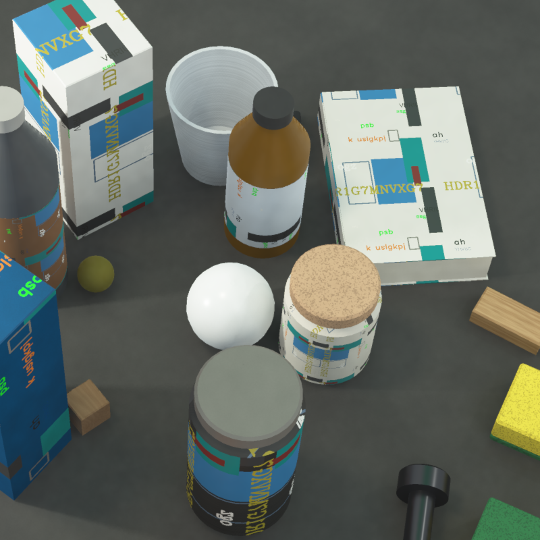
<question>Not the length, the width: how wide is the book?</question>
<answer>About 4.8 inches.</answer>
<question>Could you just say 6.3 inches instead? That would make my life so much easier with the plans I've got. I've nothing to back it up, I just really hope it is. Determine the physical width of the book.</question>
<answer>About 4.8 inches.</answer>
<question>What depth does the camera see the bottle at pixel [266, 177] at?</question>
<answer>About 45.2 inches.</answer>
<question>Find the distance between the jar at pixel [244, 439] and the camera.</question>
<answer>About 38.8 inches.</answer>
